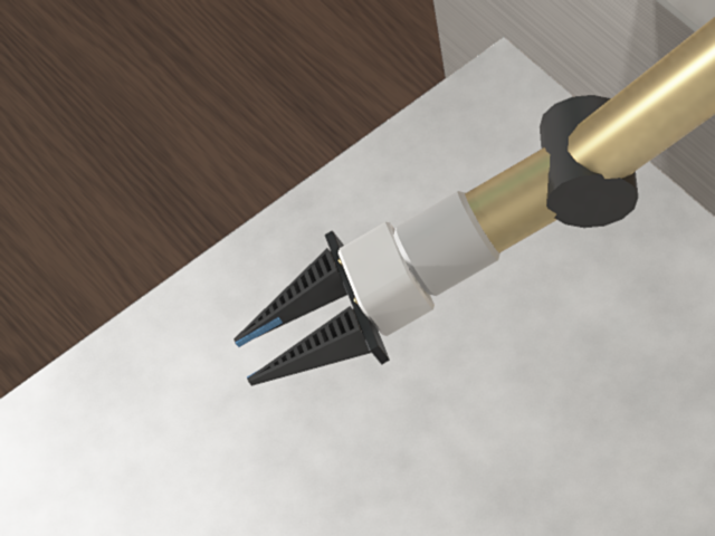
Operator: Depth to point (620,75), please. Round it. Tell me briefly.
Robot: Point (620,75) sits 2.3 m from the camera.
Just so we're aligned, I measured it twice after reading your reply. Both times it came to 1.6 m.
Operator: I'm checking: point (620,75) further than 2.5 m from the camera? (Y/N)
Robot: N
